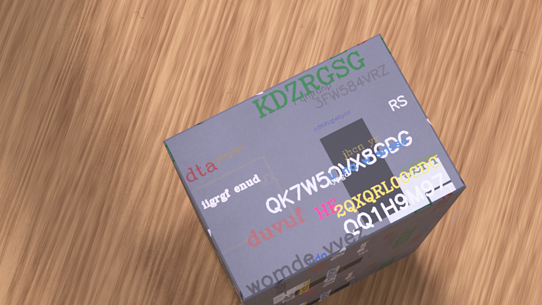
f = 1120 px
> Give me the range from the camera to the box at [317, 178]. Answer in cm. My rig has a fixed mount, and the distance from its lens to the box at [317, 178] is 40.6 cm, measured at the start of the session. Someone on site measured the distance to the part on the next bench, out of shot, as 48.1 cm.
40.6 cm
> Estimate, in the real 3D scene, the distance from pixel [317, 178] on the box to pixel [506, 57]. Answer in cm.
22.5 cm
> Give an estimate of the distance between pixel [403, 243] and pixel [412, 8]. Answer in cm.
16.1 cm
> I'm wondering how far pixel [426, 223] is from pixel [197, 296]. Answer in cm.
15.5 cm
